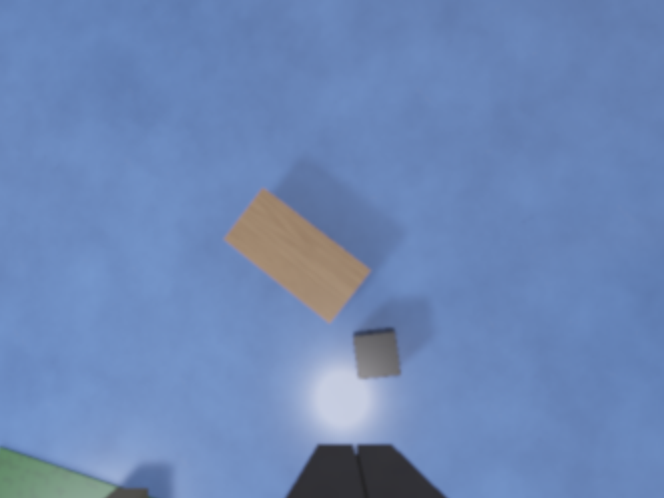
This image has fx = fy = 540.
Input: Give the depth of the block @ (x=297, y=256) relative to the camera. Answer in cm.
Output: approx. 39.3 cm
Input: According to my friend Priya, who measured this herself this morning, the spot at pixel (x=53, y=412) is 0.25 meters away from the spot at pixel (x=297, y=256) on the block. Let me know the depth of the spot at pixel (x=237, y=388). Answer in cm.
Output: approx. 42.8 cm
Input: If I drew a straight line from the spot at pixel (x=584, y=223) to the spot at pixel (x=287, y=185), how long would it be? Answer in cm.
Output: approx. 22.7 cm
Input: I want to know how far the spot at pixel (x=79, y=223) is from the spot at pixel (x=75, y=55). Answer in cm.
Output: approx. 14.6 cm
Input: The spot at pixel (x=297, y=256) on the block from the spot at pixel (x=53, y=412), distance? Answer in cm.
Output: 25 cm
